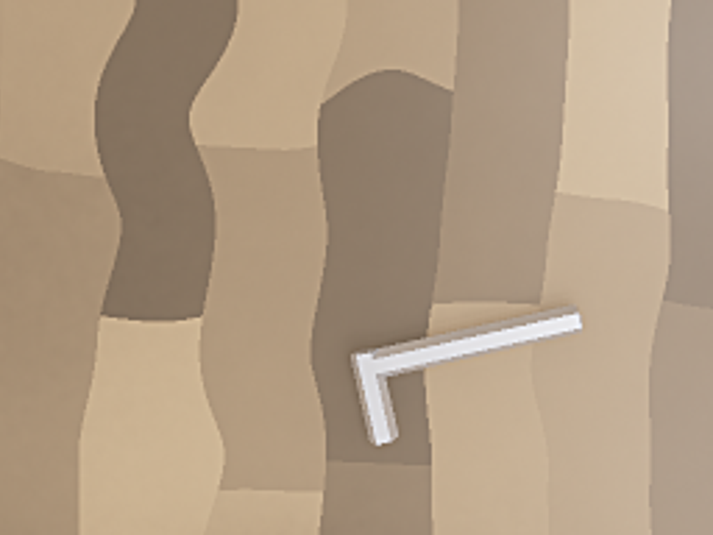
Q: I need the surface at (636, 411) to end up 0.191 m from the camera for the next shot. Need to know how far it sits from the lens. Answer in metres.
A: 0.245
